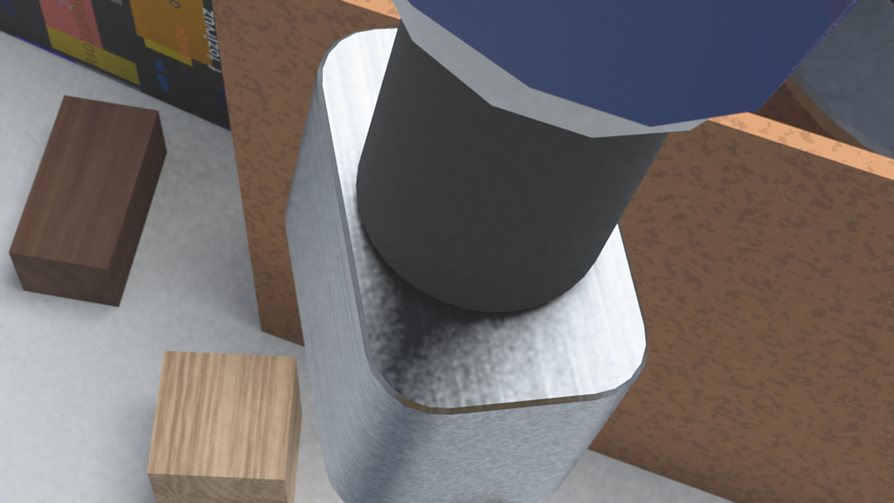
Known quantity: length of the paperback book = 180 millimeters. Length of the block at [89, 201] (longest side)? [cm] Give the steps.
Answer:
Depth: about 66.7 cm
Edges: (58, 296), (118, 104)
Span in pixels = sqrt((118 - 58)^2 + (296 - 104)^2) = 201 px
Focal length: about 1740 px
Physical span = depth * span in pixels / focal length = 66.7 * 201 / 1740 = 7.7 cm
